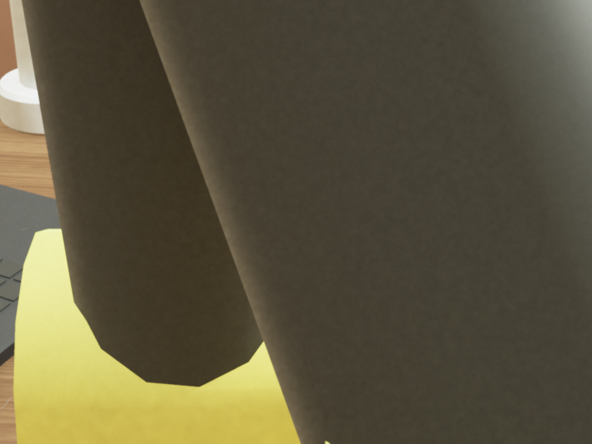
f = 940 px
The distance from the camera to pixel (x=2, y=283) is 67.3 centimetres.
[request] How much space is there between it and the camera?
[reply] 67.3 centimetres
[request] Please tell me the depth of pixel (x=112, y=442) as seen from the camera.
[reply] 36.1 centimetres
